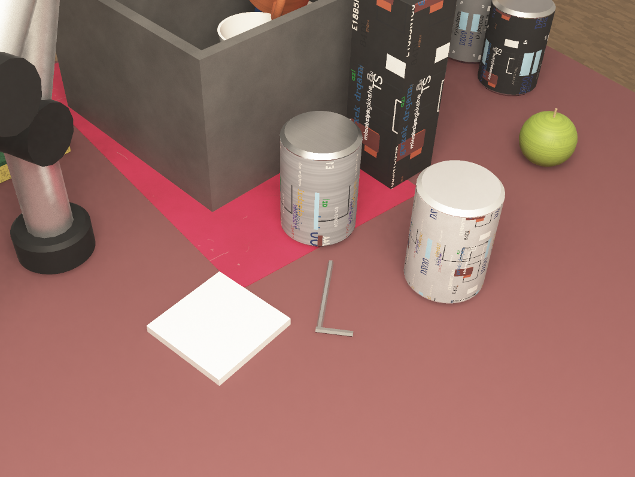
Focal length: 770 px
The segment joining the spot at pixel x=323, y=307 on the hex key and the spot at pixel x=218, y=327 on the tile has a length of 3.7 in.
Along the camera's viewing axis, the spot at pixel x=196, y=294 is 26.7 in out.
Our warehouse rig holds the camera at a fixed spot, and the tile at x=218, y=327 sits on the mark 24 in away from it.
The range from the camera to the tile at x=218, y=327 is 24 in.
